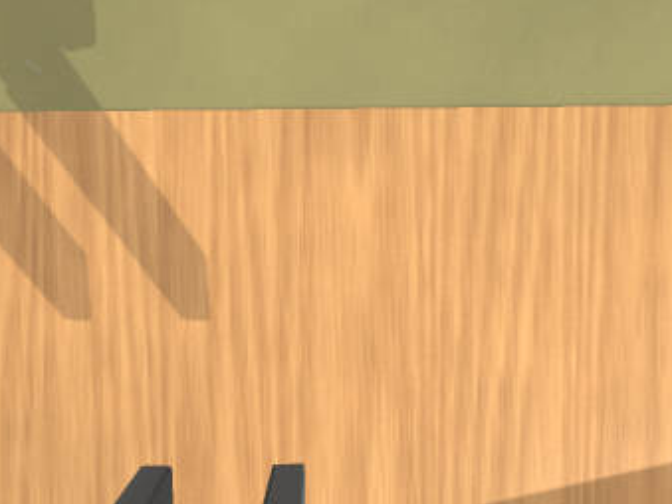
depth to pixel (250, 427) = 17.8 cm
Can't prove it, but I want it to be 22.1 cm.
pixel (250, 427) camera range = 17.8 cm
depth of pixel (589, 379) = 17.2 cm
